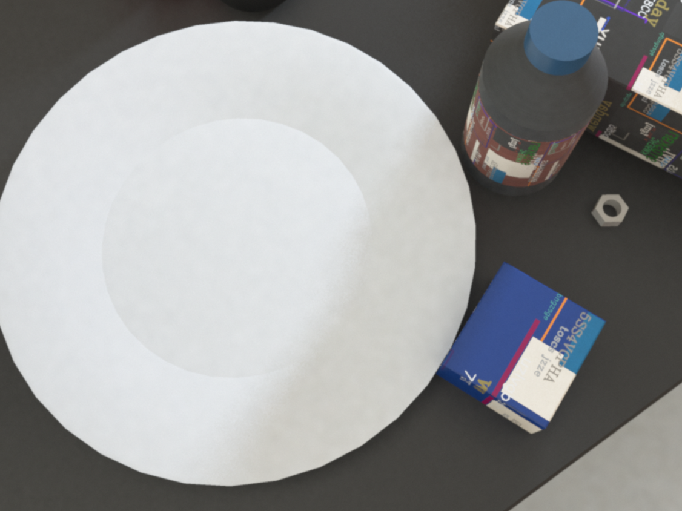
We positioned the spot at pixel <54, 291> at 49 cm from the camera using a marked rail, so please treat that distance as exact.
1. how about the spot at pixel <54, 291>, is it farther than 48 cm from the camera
yep
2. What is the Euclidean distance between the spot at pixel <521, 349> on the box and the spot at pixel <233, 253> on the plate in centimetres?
18 cm
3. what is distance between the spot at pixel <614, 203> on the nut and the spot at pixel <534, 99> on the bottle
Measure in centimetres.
13 cm
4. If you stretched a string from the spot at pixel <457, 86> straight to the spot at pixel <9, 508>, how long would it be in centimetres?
37 cm
